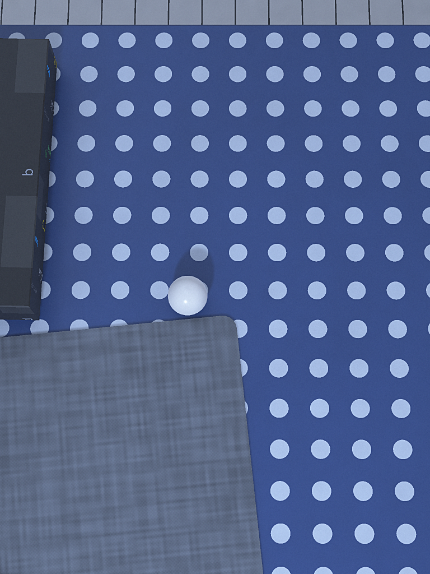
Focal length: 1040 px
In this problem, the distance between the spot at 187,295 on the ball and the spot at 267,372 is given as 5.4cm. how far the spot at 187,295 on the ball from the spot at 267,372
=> 5.4cm
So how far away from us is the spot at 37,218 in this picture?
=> It's 49.6cm away.
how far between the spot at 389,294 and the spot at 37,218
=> It comes to 17.5cm.
